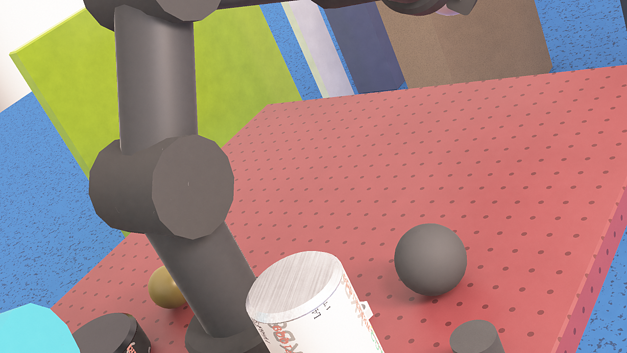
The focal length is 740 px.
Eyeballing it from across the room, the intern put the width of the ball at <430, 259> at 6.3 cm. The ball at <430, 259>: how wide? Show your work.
Depth ≈ 57.1 cm
Endpoints: (400, 239), (461, 279)
Size in pixels = √((461 - 400)² + (279 - 239)²) = 73 px
Physical size = depth · size in pixels / focal length = 57.1 · 73 / 740 = 5.6 cm
